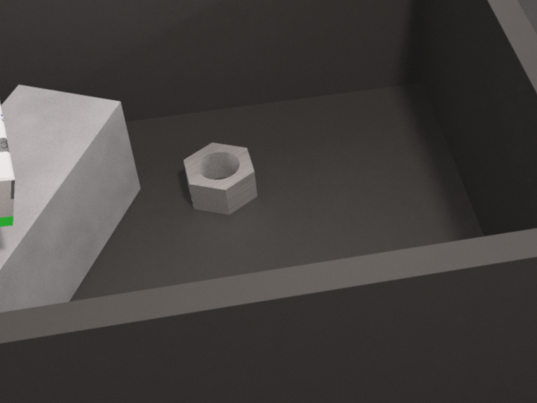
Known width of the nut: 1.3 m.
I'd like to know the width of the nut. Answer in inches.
It looks closer to 1.3 inches, so I'd double-check that 1.3 m.
